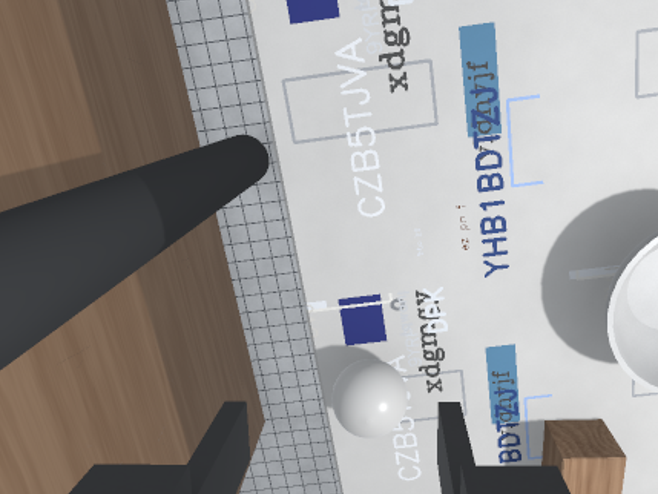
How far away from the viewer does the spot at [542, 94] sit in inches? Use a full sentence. The depth of the spot at [542, 94] is 9.7 in.
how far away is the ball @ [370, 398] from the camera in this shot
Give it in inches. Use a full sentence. The distance from the camera to the ball @ [370, 398] is 10.5 in.
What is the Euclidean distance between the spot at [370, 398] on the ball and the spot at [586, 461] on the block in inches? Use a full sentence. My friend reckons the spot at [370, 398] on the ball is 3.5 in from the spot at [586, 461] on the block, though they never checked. From the spot at [370, 398] on the ball to the spot at [586, 461] on the block it is 5 in.
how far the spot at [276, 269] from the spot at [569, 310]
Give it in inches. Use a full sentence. The straight-line distance between the spot at [276, 269] and the spot at [569, 310] is 30.1 in.
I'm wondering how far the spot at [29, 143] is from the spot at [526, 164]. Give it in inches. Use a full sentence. A string stretched from the spot at [526, 164] to the spot at [29, 143] would measure 18.8 in.
